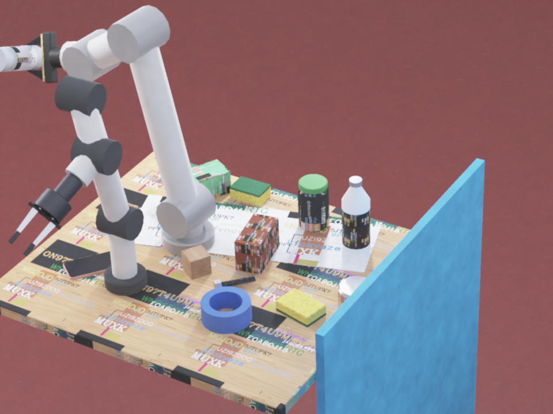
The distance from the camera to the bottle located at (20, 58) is 4.2 metres.
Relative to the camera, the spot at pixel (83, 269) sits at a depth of 4.2 metres.
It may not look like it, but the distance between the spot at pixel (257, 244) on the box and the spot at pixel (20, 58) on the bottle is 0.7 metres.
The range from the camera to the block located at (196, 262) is 3.9 metres.
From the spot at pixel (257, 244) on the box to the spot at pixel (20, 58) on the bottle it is 0.7 metres.
